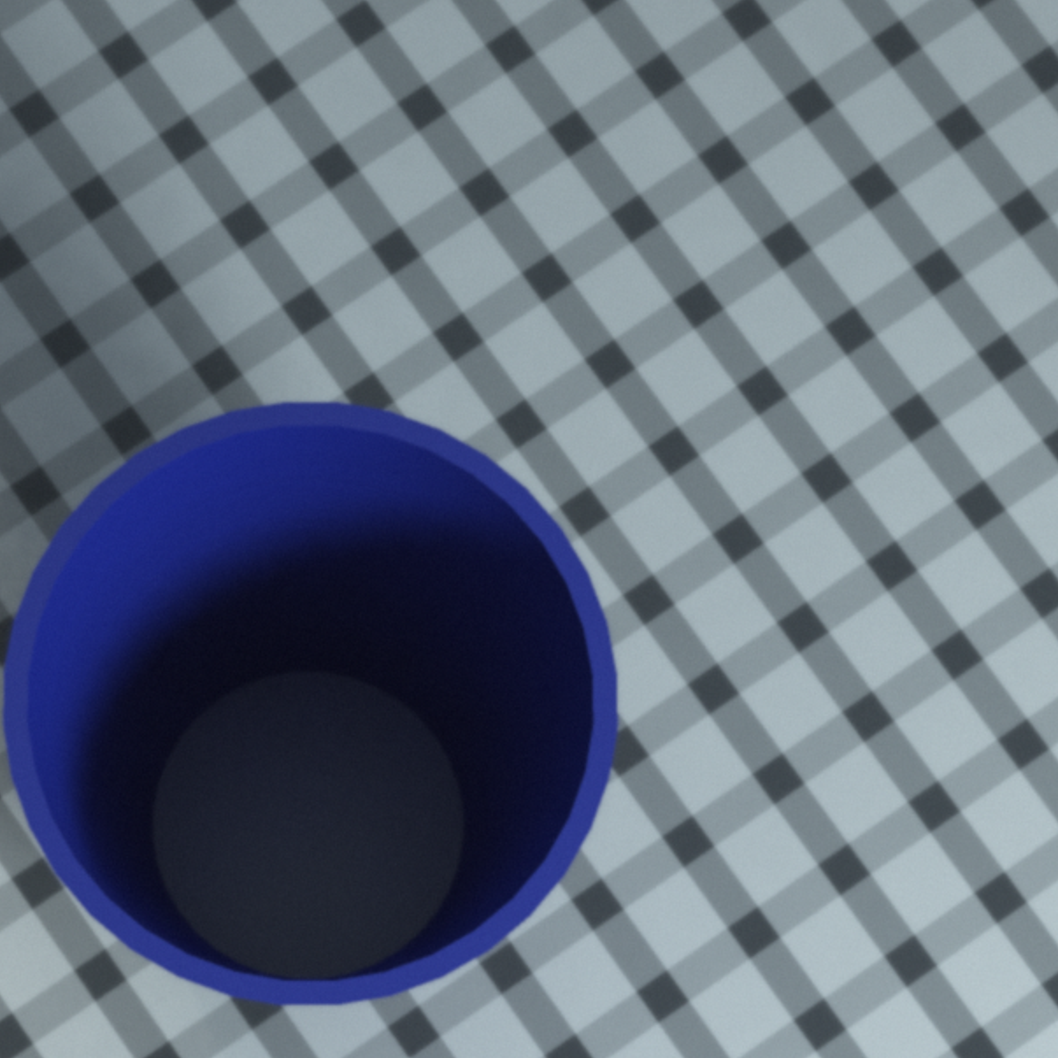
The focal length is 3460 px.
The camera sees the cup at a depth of 52 cm.
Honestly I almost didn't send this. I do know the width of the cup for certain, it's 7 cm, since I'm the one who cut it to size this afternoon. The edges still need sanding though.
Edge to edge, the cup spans 7 cm.
